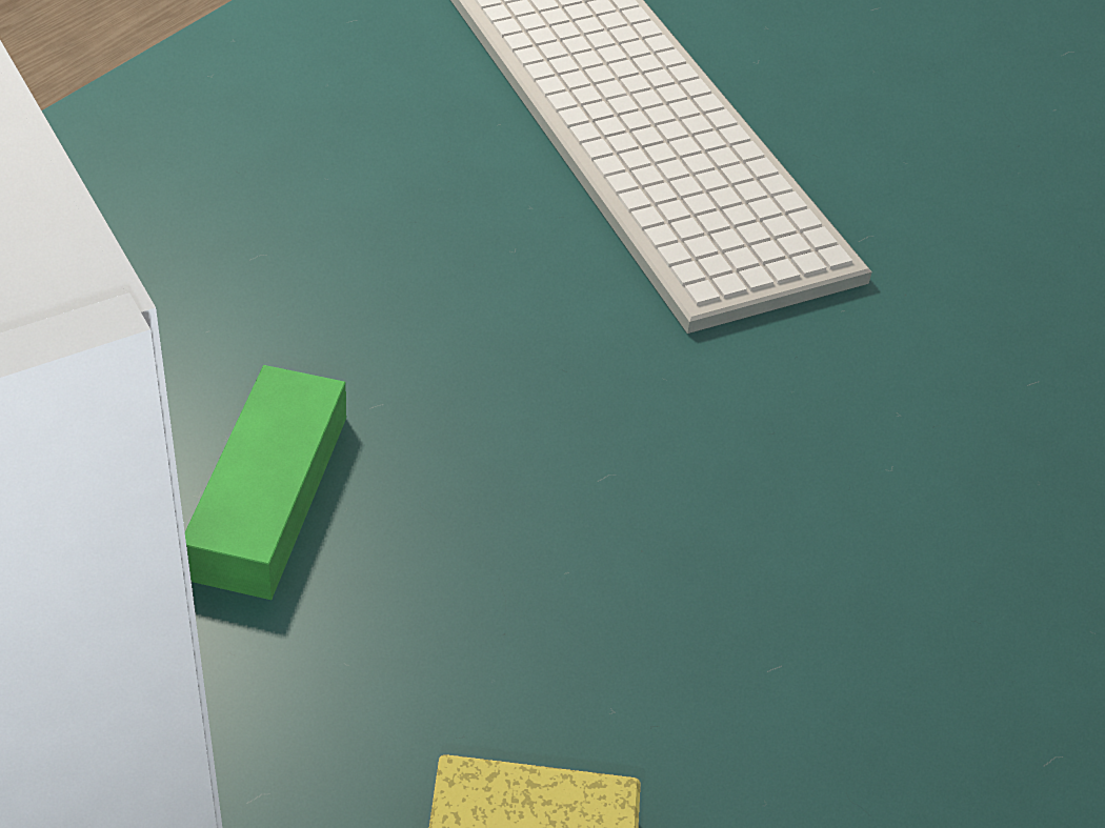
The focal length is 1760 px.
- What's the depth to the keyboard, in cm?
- Roughly 118.6 cm.
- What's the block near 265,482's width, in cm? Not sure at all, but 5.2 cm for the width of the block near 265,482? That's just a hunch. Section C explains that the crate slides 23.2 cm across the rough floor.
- Roughly 5.6 cm.
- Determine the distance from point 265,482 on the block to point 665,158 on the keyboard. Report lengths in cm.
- Roughly 39.5 cm.
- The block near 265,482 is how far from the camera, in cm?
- Roughly 96.3 cm.
